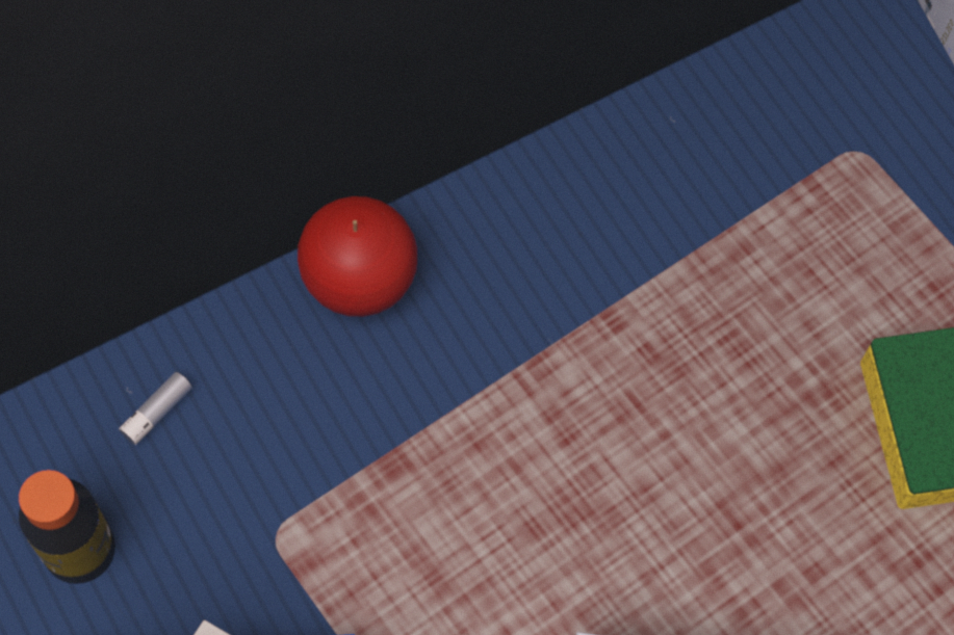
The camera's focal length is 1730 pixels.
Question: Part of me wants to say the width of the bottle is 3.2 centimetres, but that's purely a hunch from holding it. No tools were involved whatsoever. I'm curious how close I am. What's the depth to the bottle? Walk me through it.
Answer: Actual size ~ 4.2 cm
Edges: (33, 547), (96, 505)
Size in pixels = sqrt((96 - 33)**2 + (547 - 505)**2) = 76 px
Depth = focal length * actual size / size in pixels = 1730 * 4.2 / 76 = 95.6 cm
